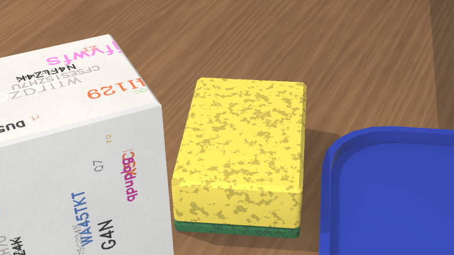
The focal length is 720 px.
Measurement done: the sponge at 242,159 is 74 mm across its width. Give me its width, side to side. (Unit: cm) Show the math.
Physical span = 7.4 cm (from the question)
There's nothing to calculate: the width is 7.4 cm.
